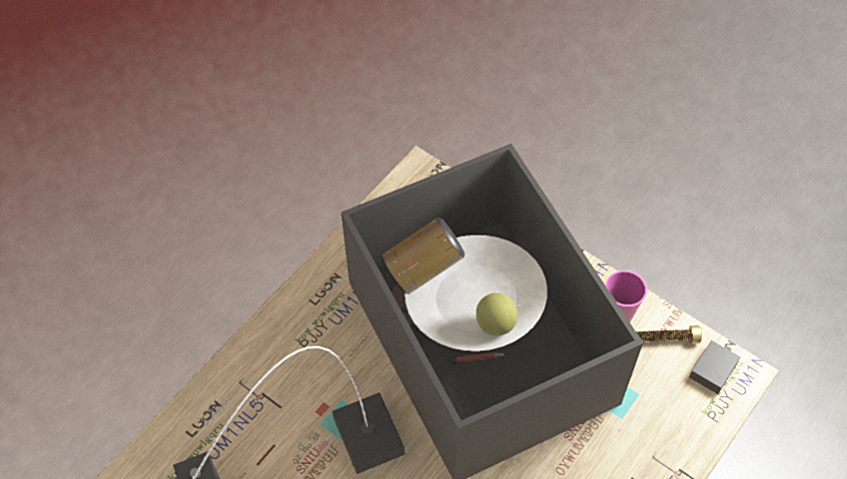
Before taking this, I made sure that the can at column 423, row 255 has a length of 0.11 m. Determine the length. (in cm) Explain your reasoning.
Real size = 11.0 cm (as stated)
So the length is 11.0 cm.
